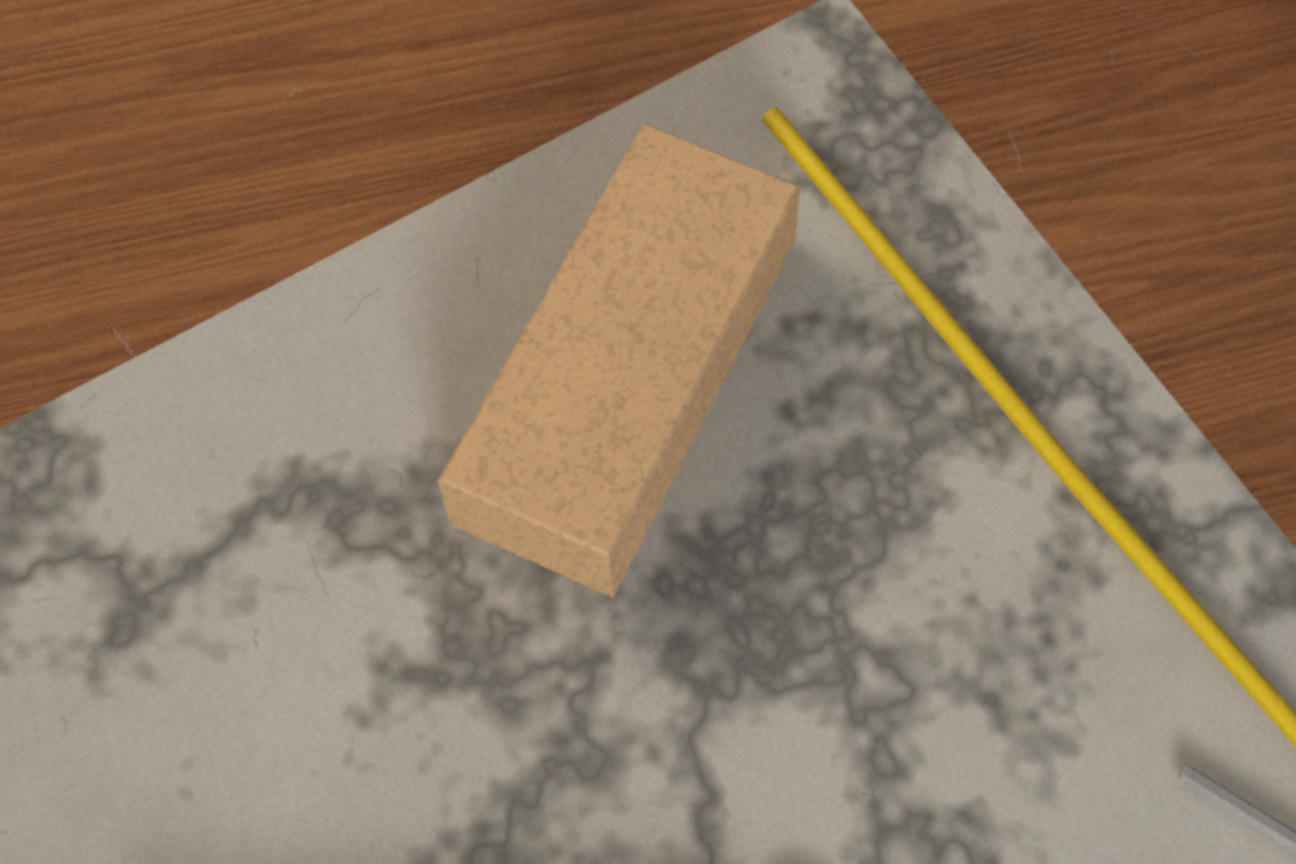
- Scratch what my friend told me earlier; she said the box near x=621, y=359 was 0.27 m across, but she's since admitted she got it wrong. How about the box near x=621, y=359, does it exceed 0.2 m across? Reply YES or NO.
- NO
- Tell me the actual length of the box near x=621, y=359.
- Roughly 0.11 m.
